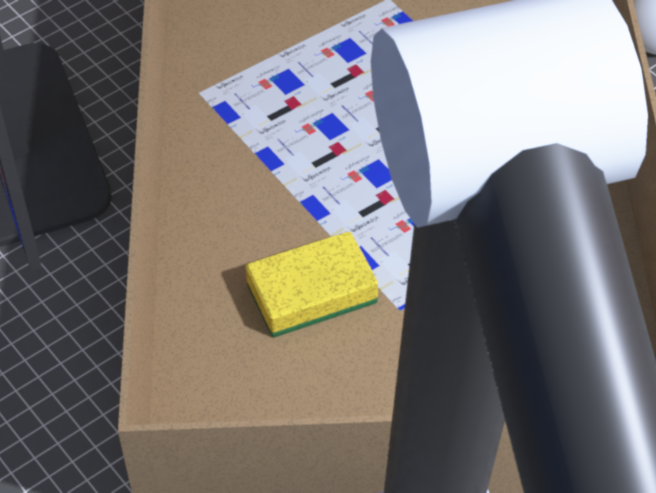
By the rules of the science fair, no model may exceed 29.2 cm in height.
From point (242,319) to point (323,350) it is 7 cm.
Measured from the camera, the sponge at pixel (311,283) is 118.4 cm away.
